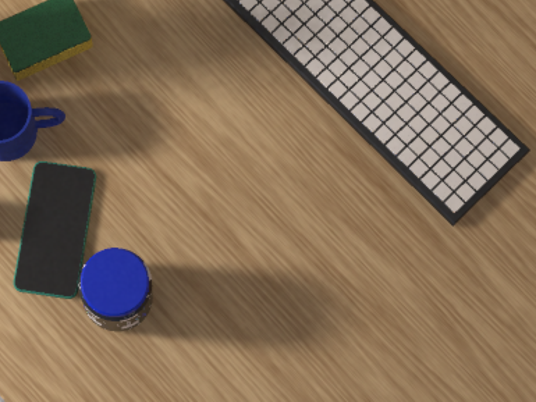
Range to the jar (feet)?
5.4 feet.
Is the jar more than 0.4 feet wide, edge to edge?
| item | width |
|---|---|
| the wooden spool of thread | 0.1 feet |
No.
